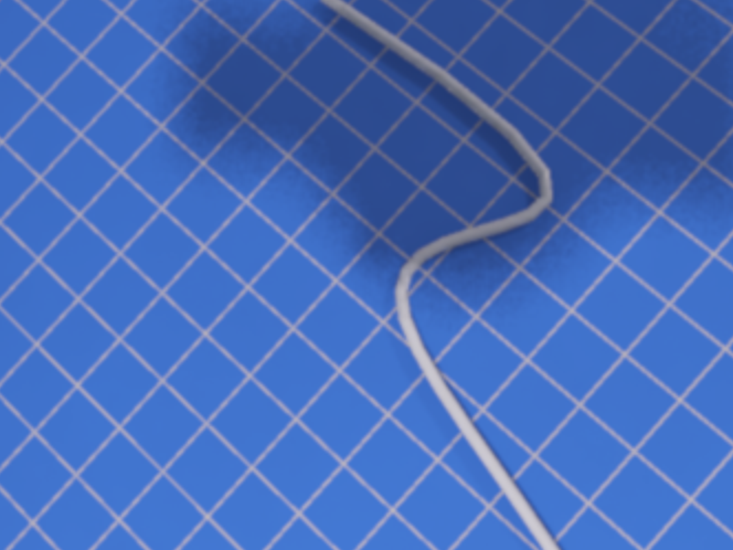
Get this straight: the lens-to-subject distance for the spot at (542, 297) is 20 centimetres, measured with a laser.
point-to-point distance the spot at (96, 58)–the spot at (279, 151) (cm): 6
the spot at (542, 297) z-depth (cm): 20
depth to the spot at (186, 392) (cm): 20
